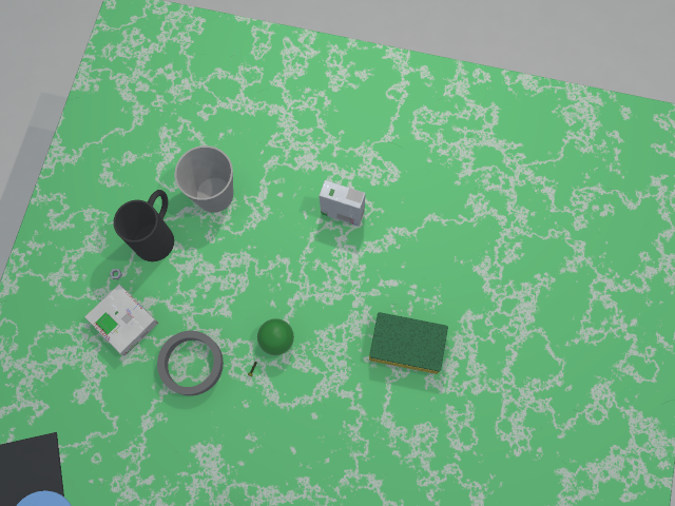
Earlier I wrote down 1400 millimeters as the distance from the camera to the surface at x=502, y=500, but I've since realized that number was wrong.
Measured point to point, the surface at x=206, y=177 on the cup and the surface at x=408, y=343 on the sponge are 434 millimeters apart.
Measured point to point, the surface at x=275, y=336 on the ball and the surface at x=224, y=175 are 292 millimeters apart.
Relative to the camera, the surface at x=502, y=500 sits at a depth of 1131 millimeters.
